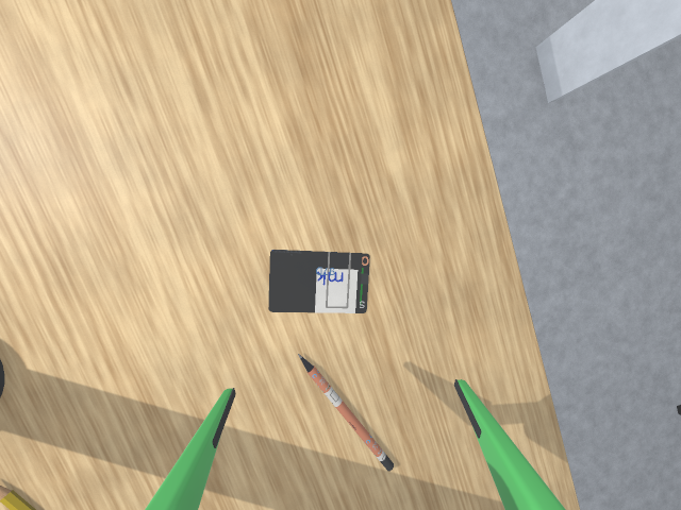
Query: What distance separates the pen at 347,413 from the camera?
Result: About 10 inches
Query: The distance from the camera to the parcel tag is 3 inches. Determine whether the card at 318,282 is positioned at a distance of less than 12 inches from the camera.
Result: Yes
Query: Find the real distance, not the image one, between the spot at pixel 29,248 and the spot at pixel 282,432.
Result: About 10 inches
